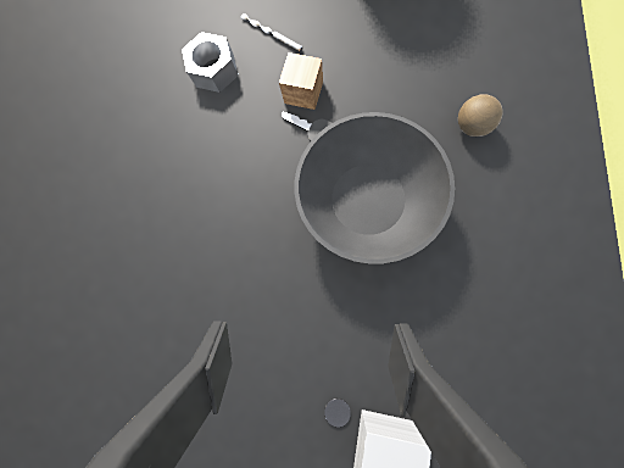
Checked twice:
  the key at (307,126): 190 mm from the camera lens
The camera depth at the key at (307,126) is 190 mm.
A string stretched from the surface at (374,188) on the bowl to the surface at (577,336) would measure 126 mm.
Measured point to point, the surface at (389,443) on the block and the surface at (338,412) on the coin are 33 mm apart.
